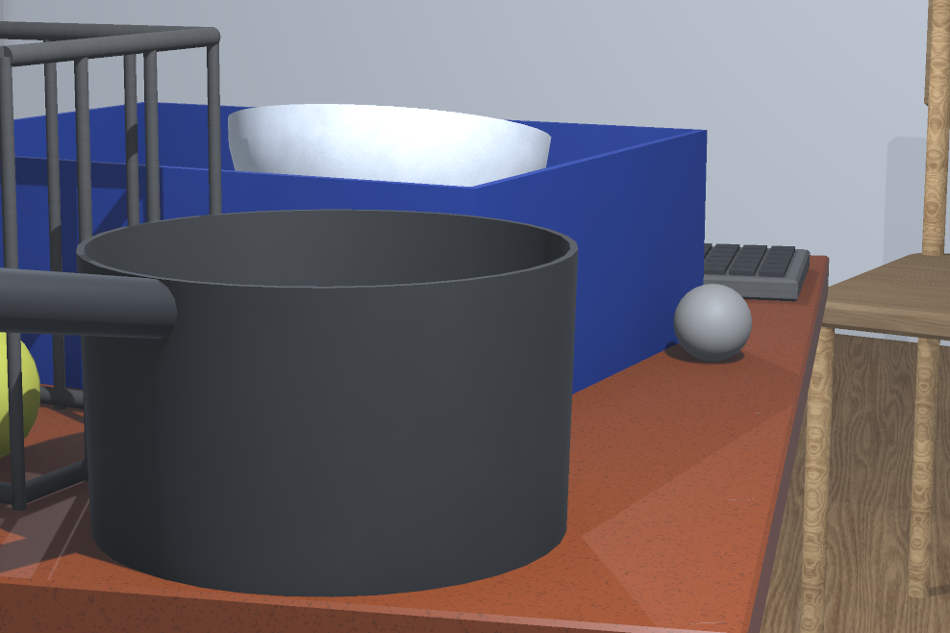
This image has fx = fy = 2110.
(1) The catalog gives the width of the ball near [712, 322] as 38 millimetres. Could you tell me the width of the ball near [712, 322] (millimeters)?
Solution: 38 millimetres
